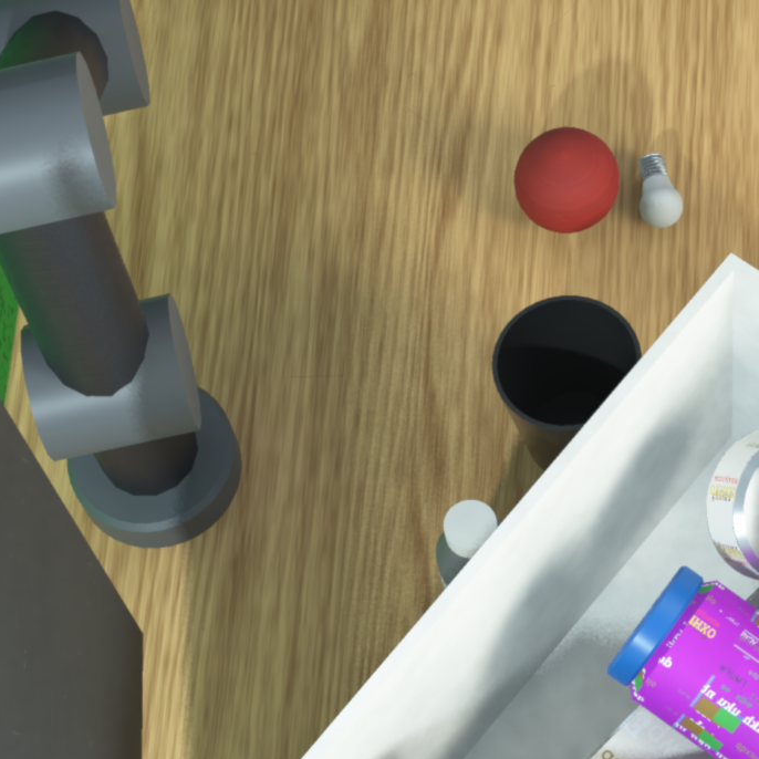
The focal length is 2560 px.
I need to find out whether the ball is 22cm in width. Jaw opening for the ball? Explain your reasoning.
Depth ≈ 160.5 cm
Edge pixels: (513, 180), (619, 180)
Apparent size = 619 - 513 = 106 px
Real size = depth × apparent size / focal length = 160.5 × 106 / 2560 = 6.6 cm
